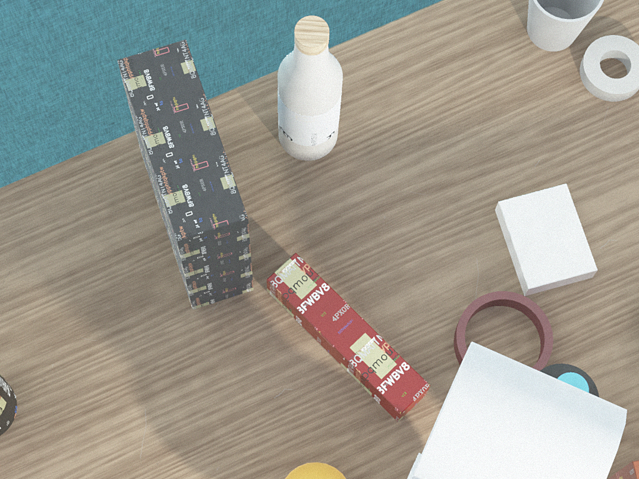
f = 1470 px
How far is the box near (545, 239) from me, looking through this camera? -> about 142.7 centimeters
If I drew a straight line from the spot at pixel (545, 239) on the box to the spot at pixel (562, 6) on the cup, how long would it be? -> about 26.3 centimeters
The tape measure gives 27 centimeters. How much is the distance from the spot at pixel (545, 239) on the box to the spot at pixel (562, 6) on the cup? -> 27 centimeters
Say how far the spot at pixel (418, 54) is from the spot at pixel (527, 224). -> about 22.5 centimeters
